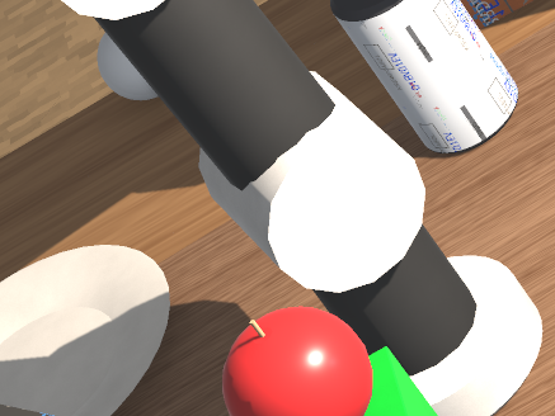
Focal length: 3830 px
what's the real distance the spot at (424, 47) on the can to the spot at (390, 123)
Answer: 0.12 m
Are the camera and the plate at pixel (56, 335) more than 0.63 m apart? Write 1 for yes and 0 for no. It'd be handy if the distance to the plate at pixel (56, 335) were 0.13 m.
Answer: 1
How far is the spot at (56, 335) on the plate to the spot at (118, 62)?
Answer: 0.21 m
